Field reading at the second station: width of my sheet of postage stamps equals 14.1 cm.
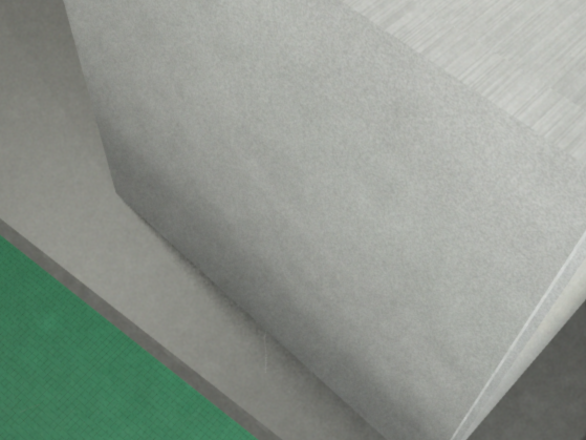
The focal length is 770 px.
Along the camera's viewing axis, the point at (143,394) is 124.3 cm out.
